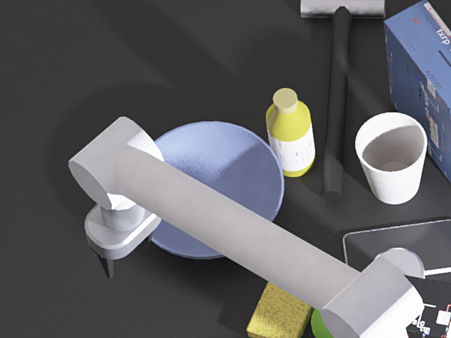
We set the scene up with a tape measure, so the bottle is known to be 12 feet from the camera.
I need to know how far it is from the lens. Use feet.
12
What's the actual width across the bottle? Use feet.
0.2
